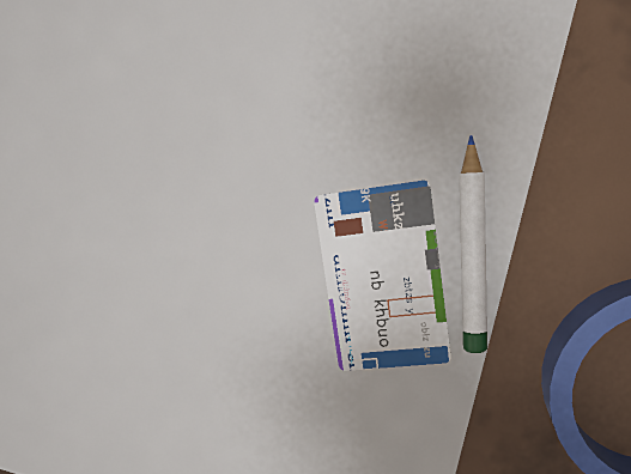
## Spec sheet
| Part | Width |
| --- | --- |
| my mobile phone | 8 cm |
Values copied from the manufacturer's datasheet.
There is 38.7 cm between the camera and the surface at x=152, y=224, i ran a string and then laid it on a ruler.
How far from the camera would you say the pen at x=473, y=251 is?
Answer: 33.3 cm
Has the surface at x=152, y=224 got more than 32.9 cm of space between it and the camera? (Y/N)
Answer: Y
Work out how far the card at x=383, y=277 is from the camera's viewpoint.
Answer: 35.8 cm
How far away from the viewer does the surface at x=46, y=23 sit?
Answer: 38.5 cm
